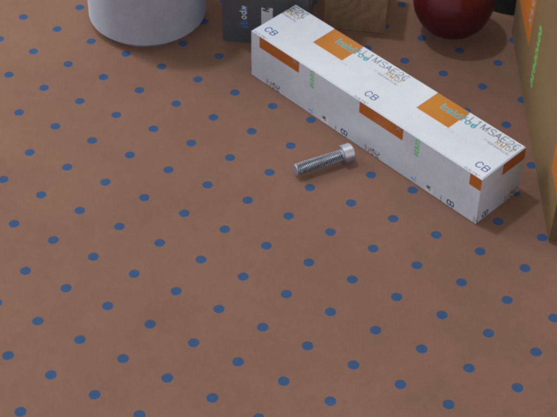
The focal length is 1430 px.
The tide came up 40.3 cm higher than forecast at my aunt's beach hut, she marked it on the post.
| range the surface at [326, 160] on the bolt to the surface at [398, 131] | 5 cm |
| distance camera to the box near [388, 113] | 89.1 cm |
